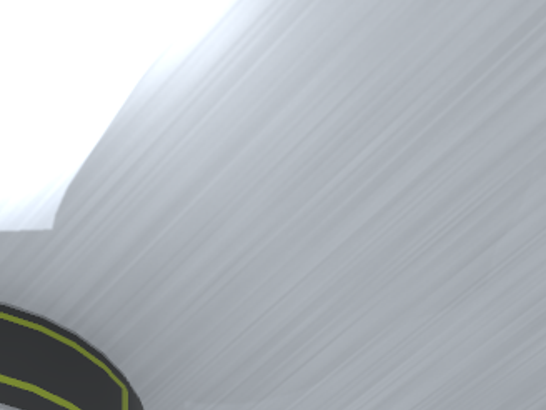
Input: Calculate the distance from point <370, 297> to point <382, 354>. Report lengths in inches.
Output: 0.6 in
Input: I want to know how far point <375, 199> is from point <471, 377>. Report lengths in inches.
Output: 2.1 in
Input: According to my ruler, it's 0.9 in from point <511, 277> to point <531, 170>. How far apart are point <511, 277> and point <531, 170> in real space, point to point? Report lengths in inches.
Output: 0.9 in
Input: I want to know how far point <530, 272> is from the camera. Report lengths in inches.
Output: 6 in
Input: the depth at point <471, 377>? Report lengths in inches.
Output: 6.5 in
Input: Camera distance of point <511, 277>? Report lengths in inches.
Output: 6 in
